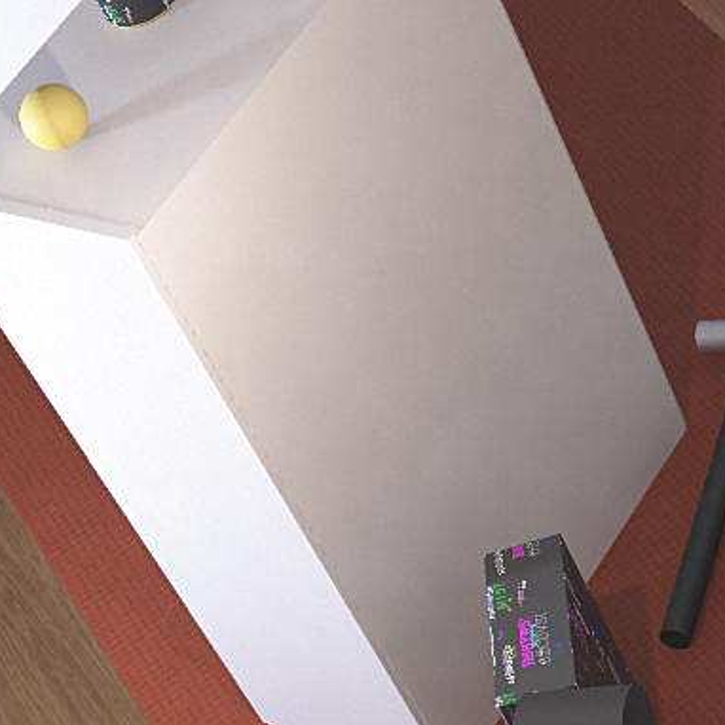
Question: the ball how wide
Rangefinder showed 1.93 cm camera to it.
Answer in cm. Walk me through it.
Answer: 1.93 cm can't be right, so I'll go by the picture.
Depth: about 193.1 cm
Endpoints: (21, 116), (88, 116)
Apparent size = 88 - 21 = 67 px
Focal length: about 3030 px
Physical size = depth * apparent size / focal length = 193.1 * 67 / 3030 = 4.3 cm
